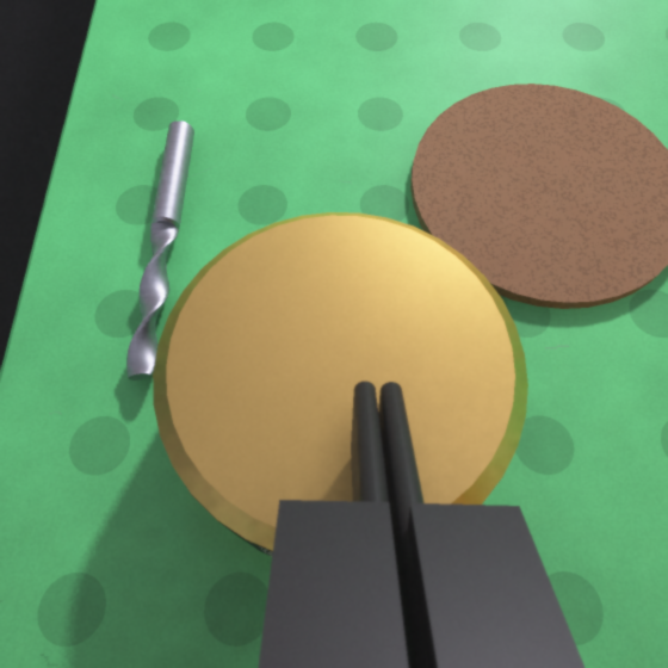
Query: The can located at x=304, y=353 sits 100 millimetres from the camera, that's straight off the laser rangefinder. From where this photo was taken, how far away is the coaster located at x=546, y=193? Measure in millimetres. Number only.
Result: 144
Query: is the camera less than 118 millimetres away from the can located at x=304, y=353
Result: yes
